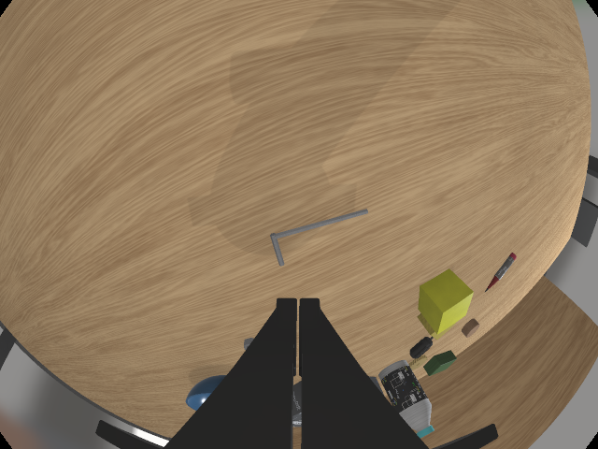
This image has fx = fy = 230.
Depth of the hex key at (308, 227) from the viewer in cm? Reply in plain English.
About 17.8 centimetres.
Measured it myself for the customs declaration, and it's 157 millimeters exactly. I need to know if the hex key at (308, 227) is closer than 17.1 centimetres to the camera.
yep
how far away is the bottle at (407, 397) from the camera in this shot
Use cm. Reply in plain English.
24.7 centimetres.
